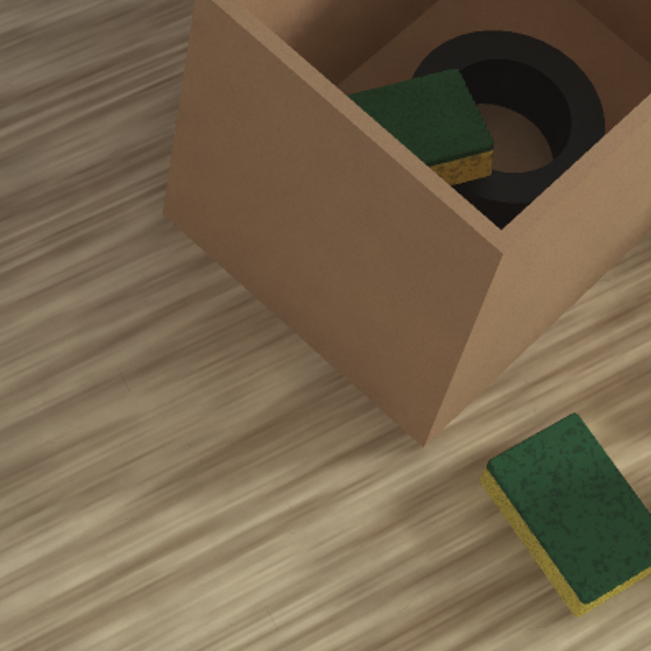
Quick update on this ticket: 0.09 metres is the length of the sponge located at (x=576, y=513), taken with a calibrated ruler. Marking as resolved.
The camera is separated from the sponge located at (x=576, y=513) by 1.21 metres.
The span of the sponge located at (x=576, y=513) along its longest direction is 0.09 metres.
